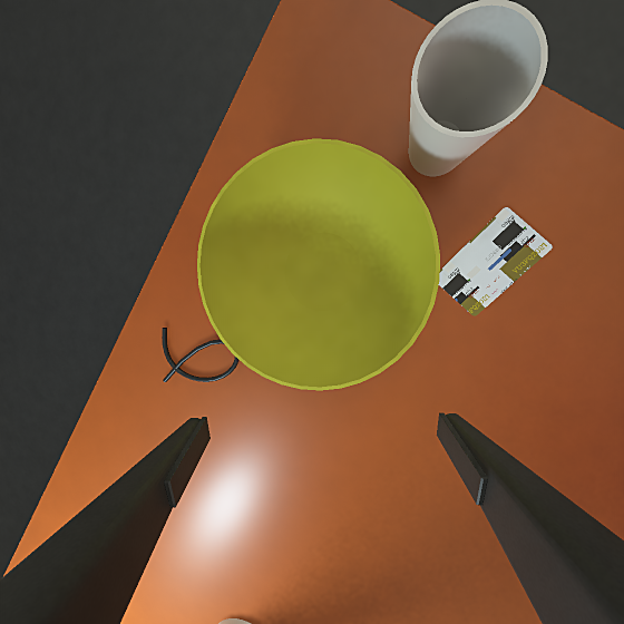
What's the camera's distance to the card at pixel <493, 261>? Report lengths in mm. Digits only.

252

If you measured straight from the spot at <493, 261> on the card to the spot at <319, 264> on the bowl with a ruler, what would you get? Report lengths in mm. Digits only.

160

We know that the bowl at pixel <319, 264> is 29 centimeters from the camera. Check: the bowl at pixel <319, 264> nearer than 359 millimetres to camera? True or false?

True.

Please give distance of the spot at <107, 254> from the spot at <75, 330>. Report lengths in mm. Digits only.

382

